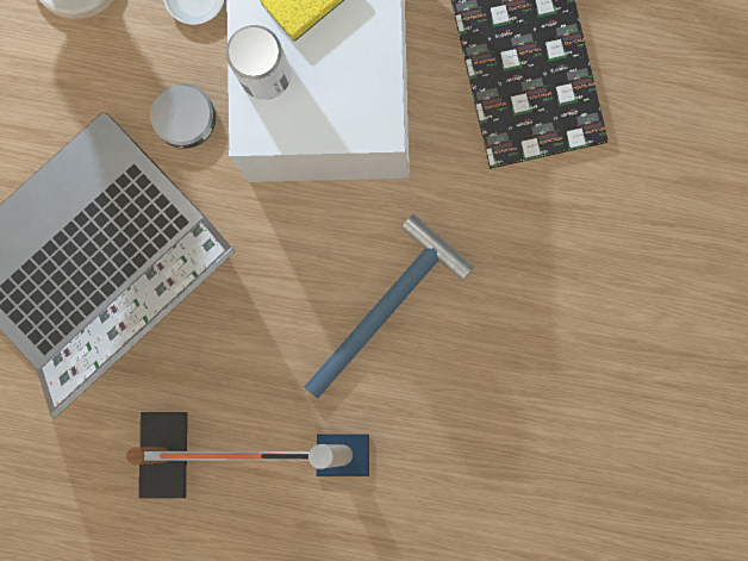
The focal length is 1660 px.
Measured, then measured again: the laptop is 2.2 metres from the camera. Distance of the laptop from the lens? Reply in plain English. 2.2 metres, as you mentioned.
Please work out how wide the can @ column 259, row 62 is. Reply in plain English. 0.06 metres
